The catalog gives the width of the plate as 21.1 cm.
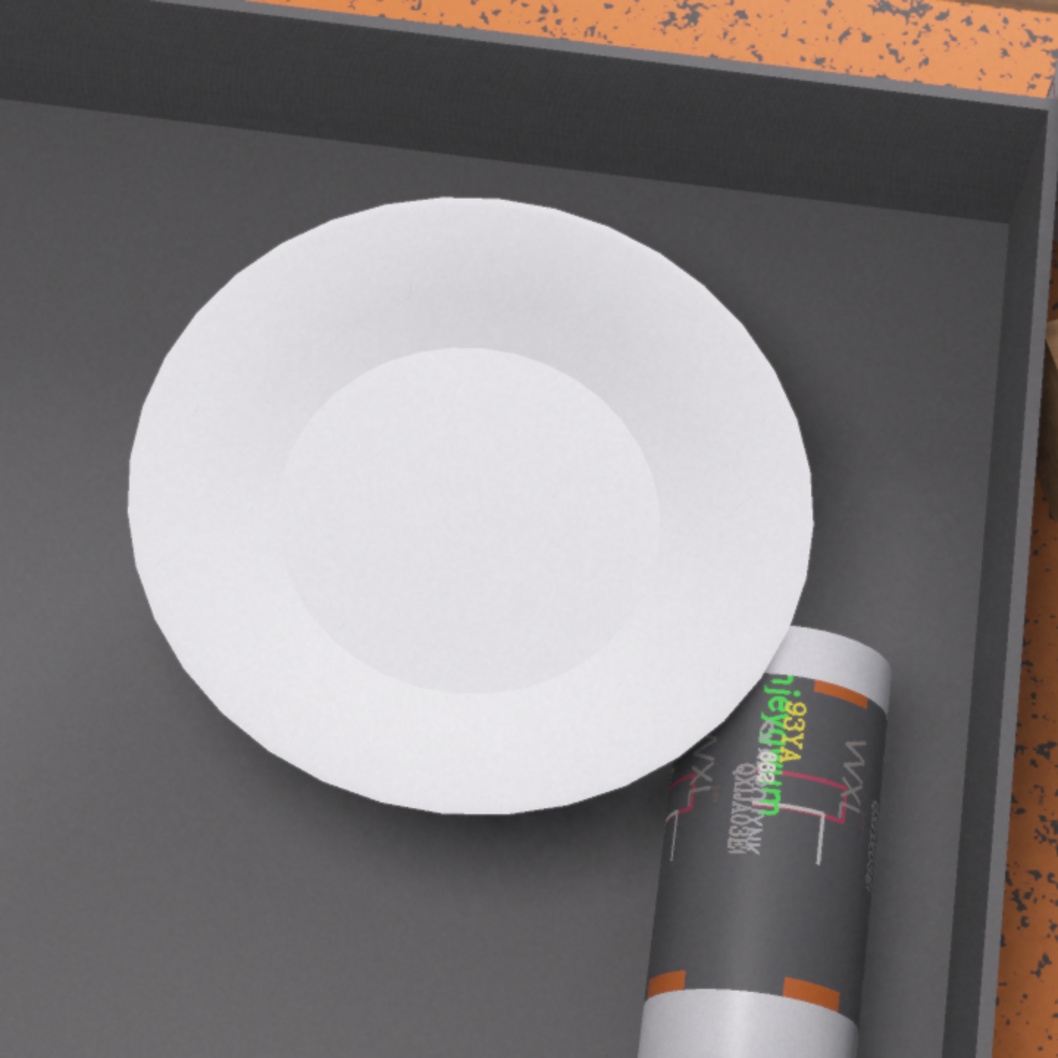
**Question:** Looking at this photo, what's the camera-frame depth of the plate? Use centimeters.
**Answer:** 95.8 cm

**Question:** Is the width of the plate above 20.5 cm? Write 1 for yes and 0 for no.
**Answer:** 1

